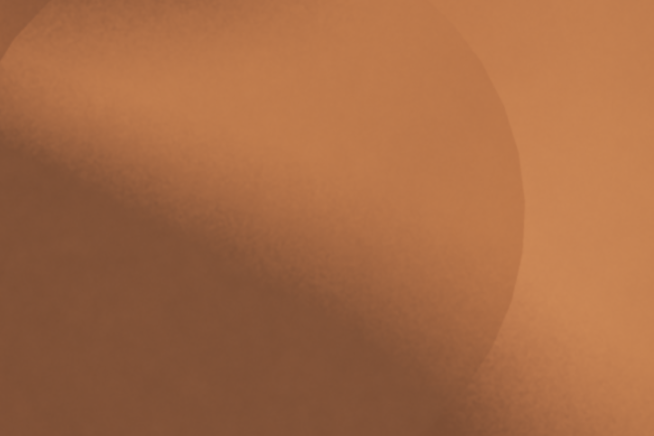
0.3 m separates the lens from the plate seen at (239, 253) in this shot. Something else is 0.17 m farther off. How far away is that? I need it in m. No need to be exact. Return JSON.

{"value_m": 0.47}

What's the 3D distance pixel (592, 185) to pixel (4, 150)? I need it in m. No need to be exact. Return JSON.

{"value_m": 0.08}

